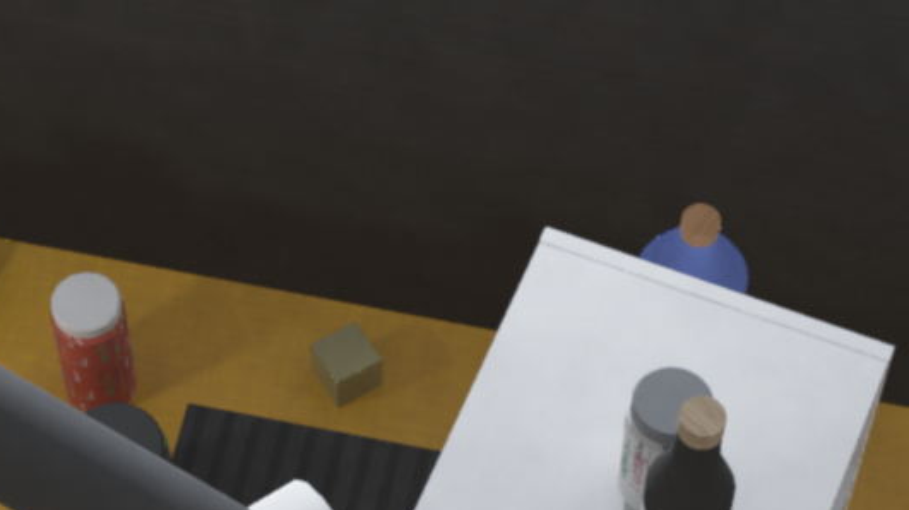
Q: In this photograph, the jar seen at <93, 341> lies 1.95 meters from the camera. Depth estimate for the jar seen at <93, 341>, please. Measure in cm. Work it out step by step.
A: Depth ≈ 195.0 cm (as stated)
So the depth is 195.0 cm.
